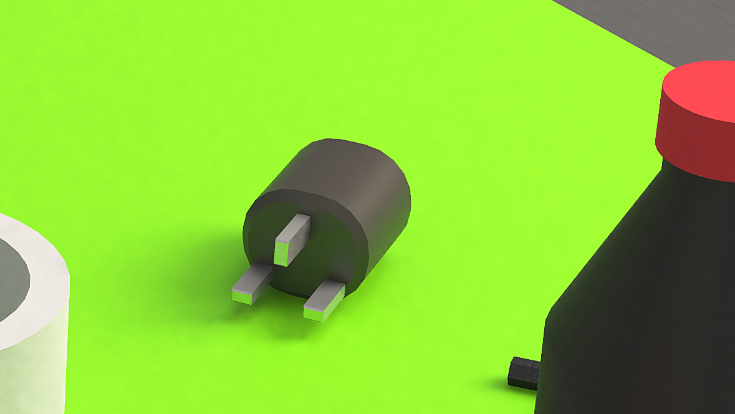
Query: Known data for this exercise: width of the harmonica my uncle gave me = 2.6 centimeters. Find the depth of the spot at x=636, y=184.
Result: Its depth is about 109 centimeters.
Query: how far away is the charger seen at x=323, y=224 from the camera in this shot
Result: Approximately 99 centimeters.
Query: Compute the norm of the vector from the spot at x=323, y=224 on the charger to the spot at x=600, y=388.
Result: Around 29.9 centimeters, point to point.
